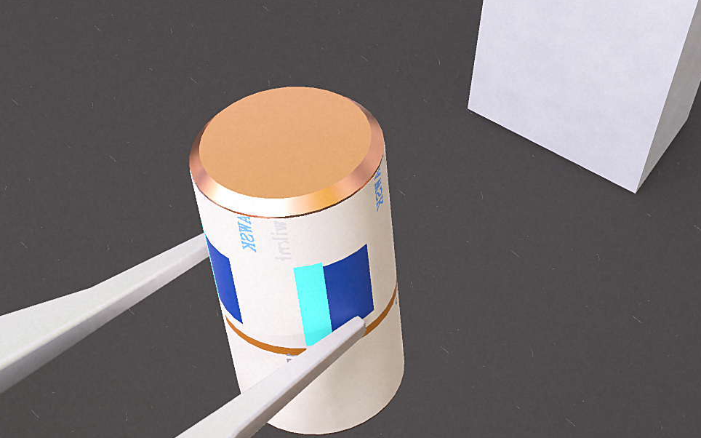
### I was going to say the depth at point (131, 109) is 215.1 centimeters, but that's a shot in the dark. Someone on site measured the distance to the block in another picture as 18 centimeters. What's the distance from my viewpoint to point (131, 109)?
~166.8 centimeters

